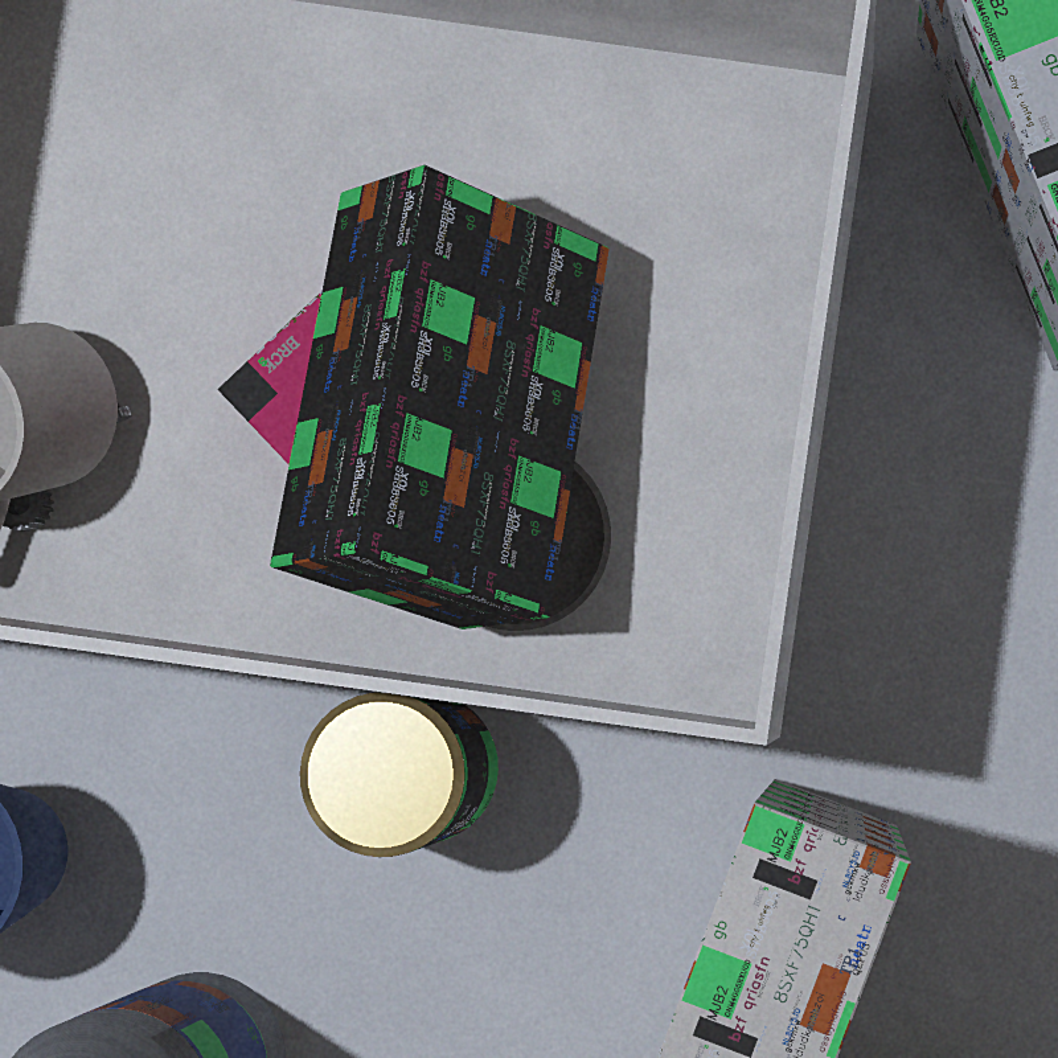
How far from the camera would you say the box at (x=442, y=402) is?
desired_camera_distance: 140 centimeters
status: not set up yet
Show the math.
Real size ~ 11.4 cm
Edges: (308, 371), (579, 423)
Size in pixels = sqrt((579 - 308)**2 + (423 - 371)**2) = 276 px
Focal length ~ 2920 px
Depth = focal length * real size / size in pixels = 2920 * 11.4 / 276 = 120.6 cm
